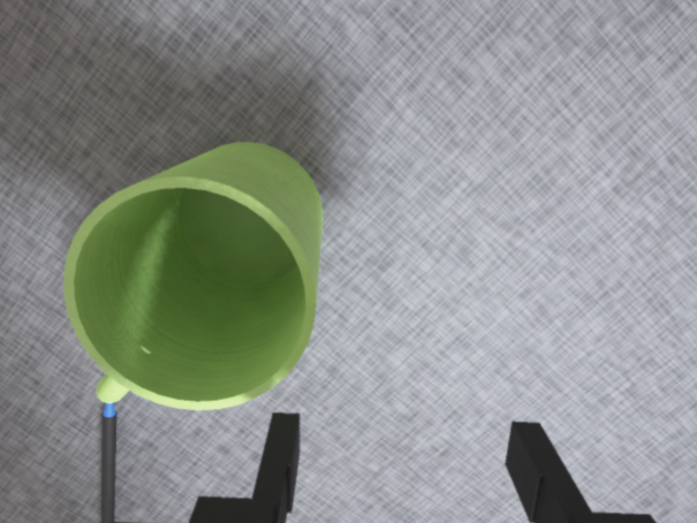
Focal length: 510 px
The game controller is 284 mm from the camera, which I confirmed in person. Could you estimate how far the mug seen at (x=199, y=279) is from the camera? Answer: Around 243 mm
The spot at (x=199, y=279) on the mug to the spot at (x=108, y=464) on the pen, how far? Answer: Around 137 mm
